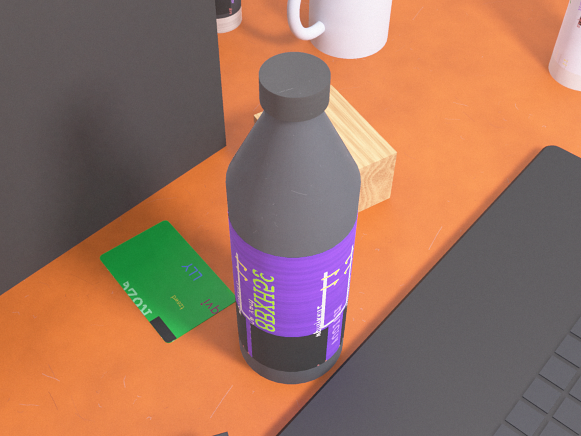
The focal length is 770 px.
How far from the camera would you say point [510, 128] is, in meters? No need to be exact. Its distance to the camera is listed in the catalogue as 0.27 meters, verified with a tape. 0.27 meters
